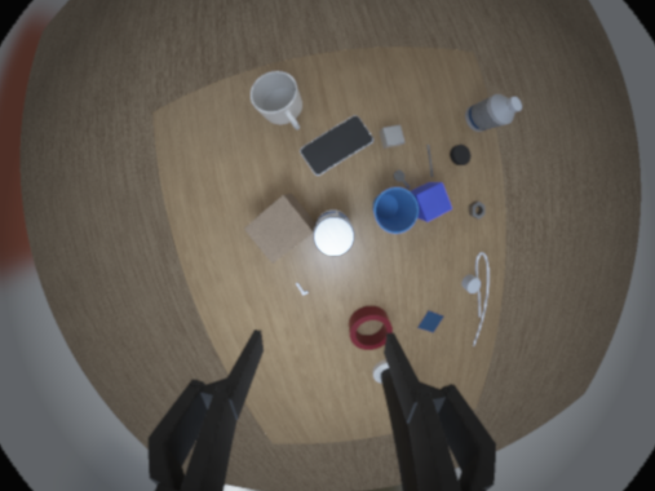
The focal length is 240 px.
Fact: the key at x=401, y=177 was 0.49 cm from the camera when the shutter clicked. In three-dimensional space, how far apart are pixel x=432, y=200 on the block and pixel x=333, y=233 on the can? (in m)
Approximately 0.207 m.
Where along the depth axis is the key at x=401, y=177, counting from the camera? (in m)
It looks closer to 0.492 m, so I'd double-check that 0.49 cm.
